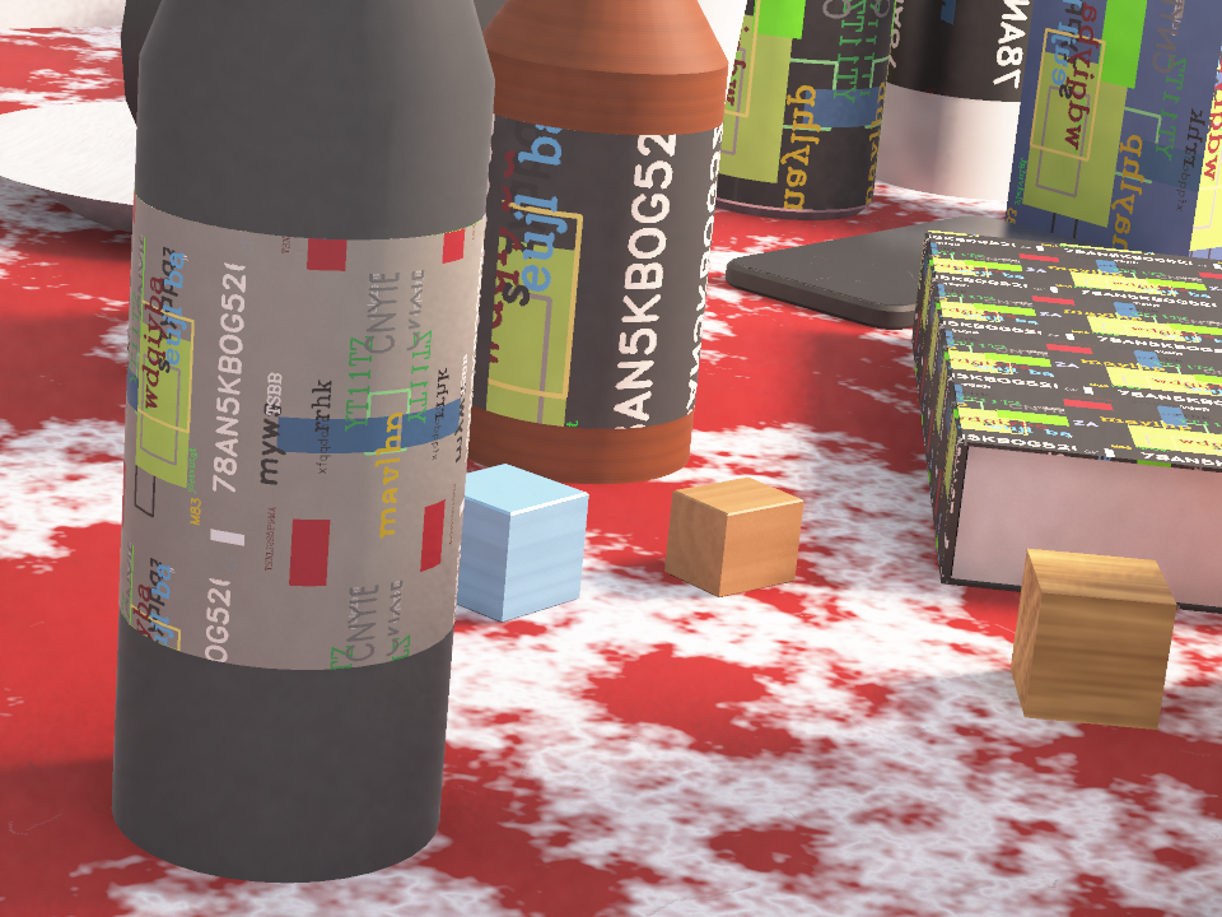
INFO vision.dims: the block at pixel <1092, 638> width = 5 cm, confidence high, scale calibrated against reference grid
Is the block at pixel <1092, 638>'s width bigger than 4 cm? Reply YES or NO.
YES

